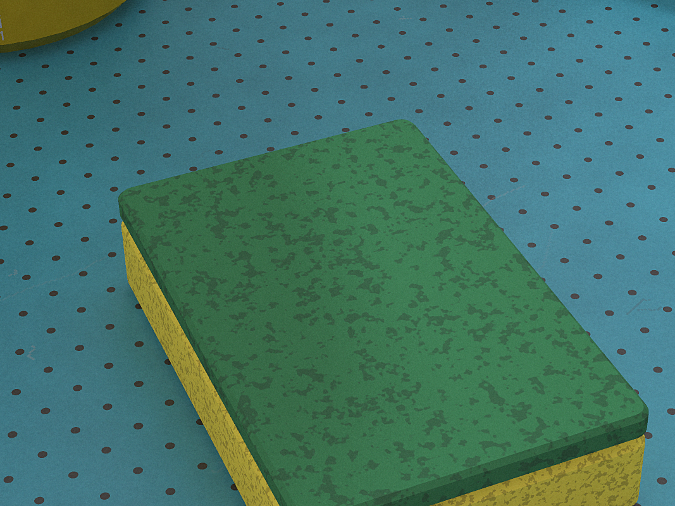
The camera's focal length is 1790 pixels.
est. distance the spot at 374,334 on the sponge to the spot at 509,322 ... 26 millimeters
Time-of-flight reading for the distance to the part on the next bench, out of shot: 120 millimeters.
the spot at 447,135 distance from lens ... 435 millimeters
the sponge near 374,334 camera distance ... 339 millimeters
